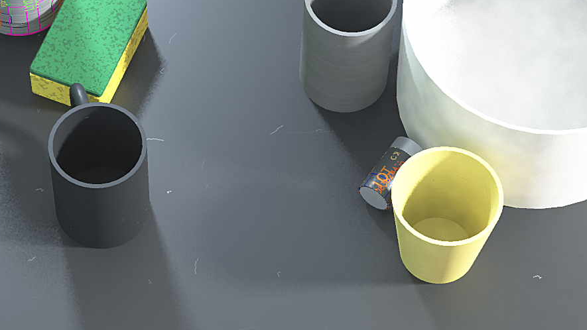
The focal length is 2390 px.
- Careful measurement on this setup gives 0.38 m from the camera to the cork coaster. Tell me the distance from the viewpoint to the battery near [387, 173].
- About 1.72 m from the camera.
